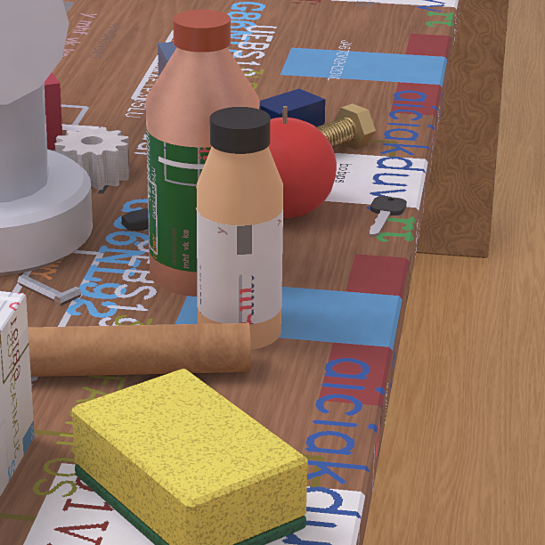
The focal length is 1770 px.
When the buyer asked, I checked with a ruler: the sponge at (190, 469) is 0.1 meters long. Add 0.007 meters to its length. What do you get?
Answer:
0.107 meters
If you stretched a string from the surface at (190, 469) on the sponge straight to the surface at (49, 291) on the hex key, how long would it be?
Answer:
0.235 meters
